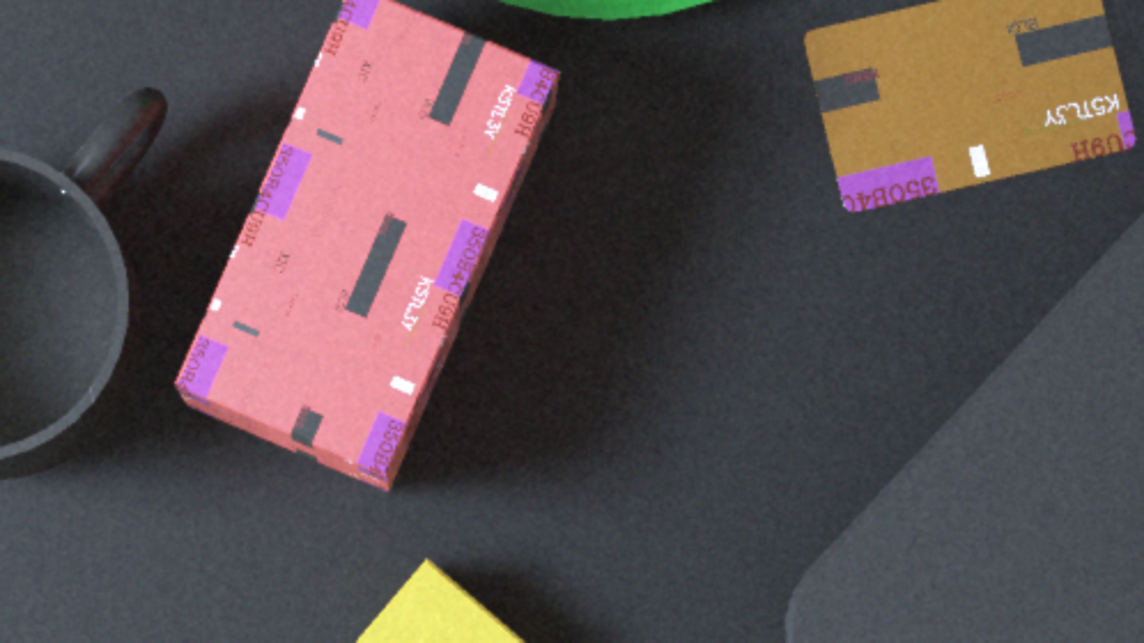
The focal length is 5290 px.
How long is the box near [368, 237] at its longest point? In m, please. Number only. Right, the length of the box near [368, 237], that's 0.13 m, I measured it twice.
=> 0.13
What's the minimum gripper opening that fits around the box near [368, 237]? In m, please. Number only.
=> 0.07
